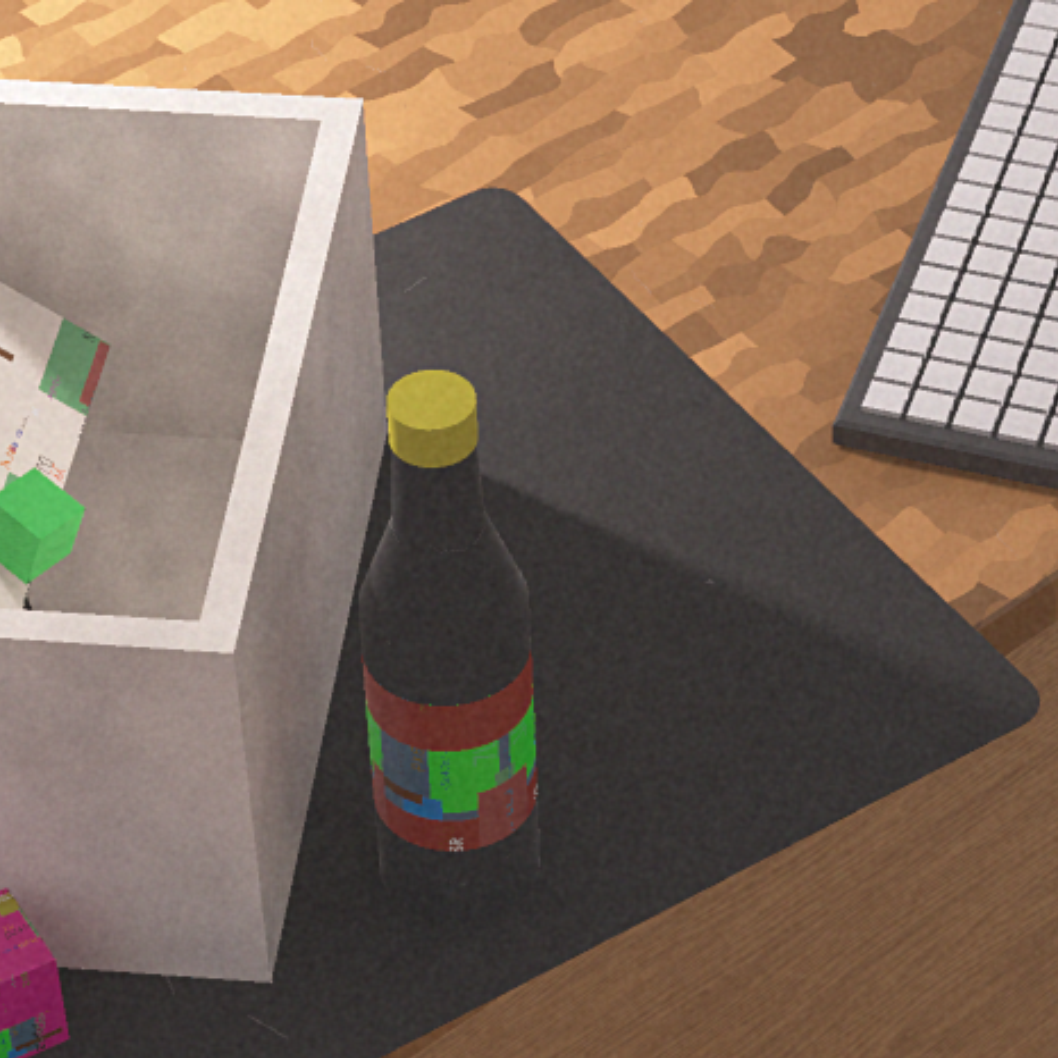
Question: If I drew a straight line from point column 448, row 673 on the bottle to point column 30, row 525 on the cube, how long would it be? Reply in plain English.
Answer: A straight line from point column 448, row 673 on the bottle to point column 30, row 525 on the cube would be 0.5 ft long.

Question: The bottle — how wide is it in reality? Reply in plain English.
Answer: Measured across, the bottle comes to 0.2 ft.

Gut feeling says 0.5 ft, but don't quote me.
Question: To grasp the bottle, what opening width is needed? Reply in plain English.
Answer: Measured across, the bottle comes to 0.2 ft.

